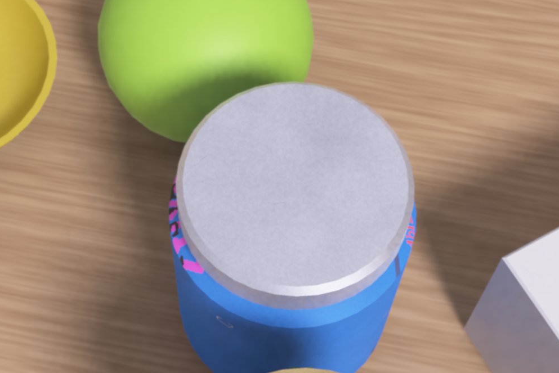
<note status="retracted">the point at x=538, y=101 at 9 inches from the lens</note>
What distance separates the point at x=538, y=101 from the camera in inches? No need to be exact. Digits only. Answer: 18
